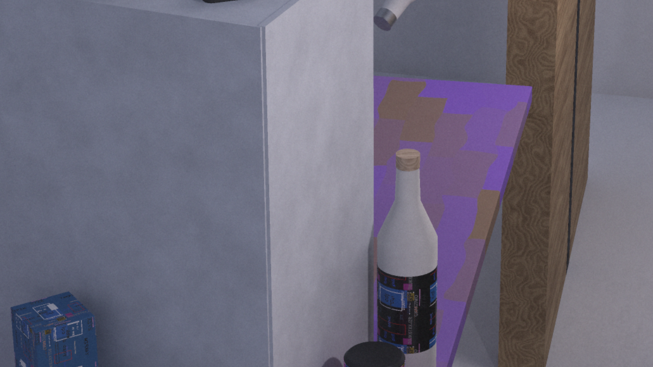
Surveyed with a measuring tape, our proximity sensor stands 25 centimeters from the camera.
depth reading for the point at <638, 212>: 465 centimeters.
